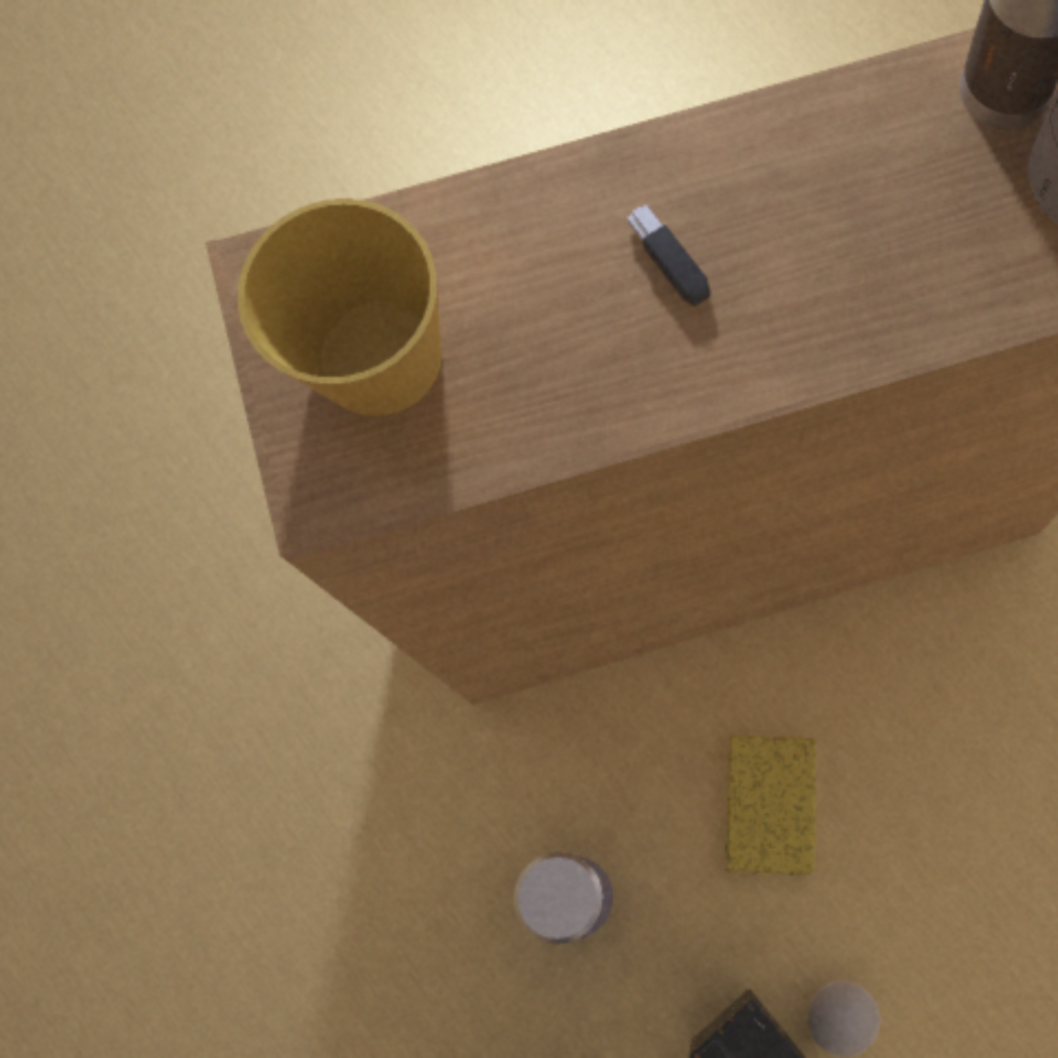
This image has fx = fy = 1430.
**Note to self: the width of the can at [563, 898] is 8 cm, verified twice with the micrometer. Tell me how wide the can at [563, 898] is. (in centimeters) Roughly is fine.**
8

